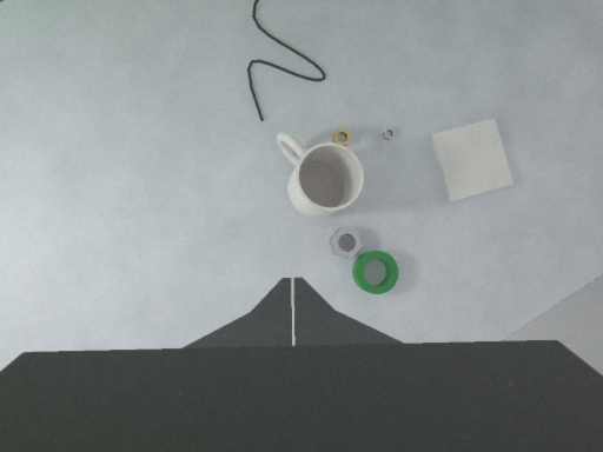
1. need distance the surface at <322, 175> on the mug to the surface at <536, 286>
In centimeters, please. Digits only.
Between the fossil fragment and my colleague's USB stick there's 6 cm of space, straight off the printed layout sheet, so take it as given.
30.1
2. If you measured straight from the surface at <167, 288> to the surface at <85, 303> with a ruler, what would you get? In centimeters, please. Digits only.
8.8
